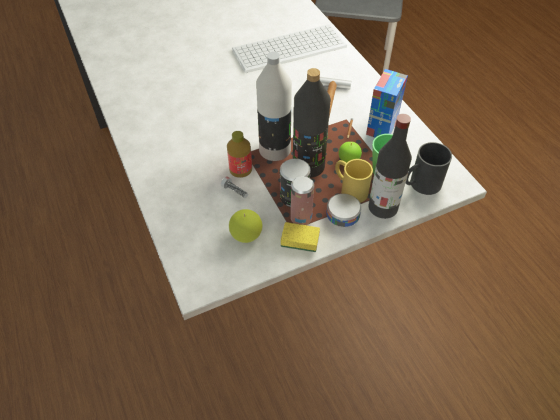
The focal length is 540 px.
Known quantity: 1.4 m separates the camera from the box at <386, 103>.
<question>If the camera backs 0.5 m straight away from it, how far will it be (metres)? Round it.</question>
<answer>1.9 m.</answer>
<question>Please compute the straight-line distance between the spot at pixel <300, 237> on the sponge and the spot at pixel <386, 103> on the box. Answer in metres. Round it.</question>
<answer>0.4 m.</answer>
